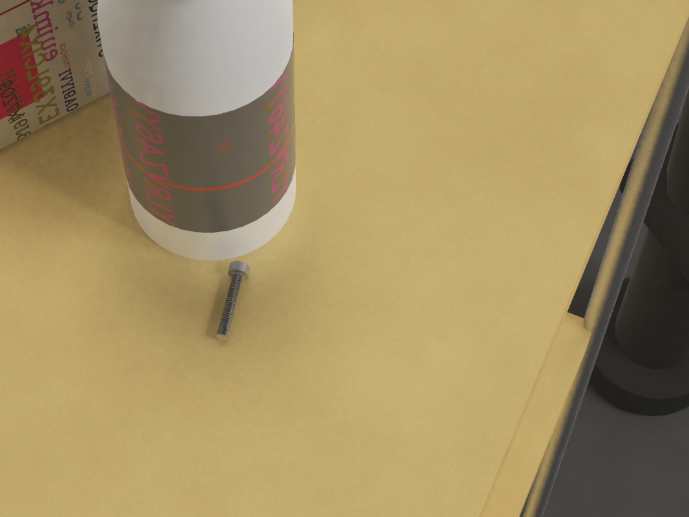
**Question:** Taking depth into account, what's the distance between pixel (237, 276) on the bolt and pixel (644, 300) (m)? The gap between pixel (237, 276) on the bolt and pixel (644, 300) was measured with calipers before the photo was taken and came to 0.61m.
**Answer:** 0.61m

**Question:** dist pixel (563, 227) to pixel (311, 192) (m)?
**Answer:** 0.07m

